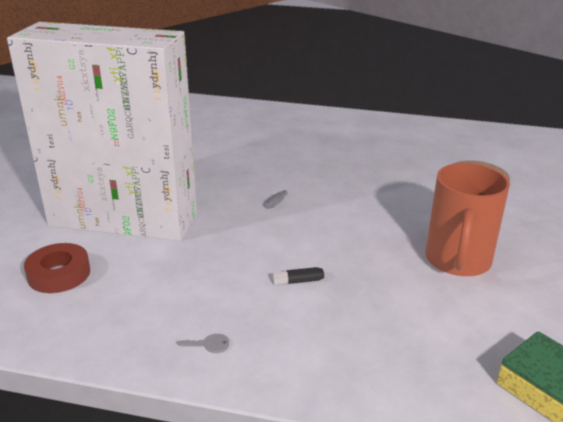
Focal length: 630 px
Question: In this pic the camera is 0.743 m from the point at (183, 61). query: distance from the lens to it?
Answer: 0.743 m.

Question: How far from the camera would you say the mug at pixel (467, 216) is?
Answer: 0.683 m.

